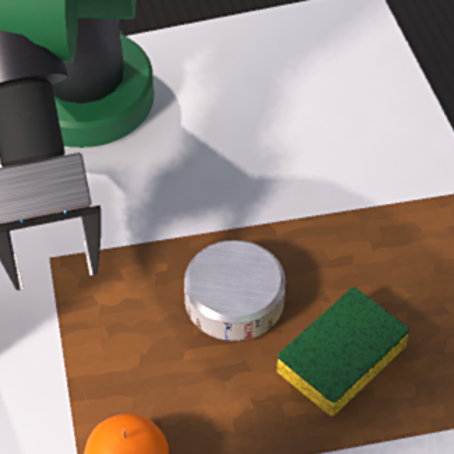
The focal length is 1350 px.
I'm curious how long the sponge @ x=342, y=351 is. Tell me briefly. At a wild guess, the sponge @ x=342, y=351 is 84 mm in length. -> It comes to about 98 mm.
